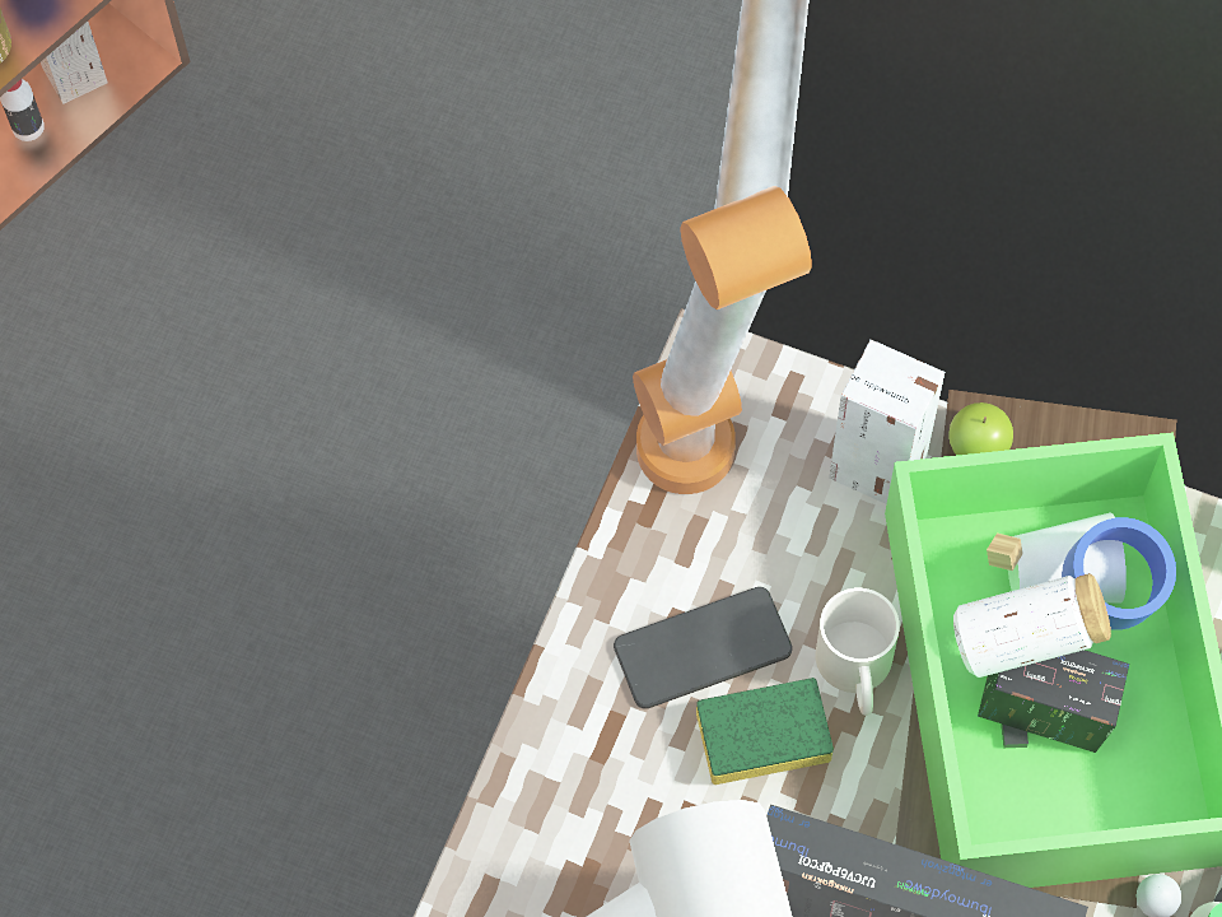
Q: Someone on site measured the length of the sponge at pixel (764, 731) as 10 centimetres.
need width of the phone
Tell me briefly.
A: 7 centimetres
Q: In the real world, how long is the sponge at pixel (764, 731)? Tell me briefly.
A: 10 centimetres, going by the figure you gave.
